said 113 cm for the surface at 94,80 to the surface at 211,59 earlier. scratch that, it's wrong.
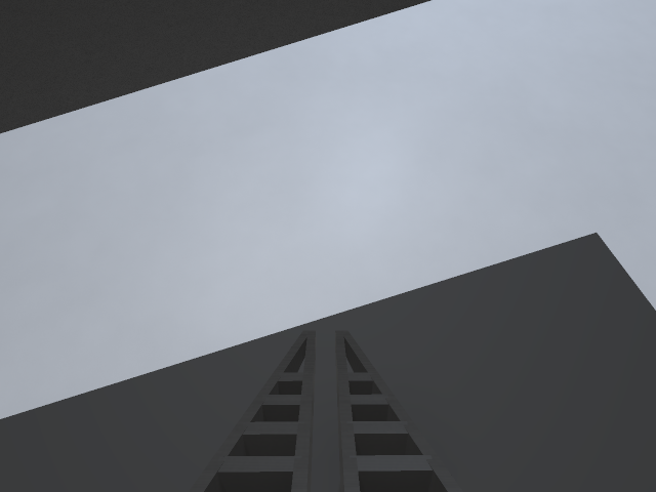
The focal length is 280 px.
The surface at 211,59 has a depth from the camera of 160.4 cm.
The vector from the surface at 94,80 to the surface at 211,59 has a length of 62.2 cm.
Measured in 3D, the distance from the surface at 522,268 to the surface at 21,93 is 230 cm.
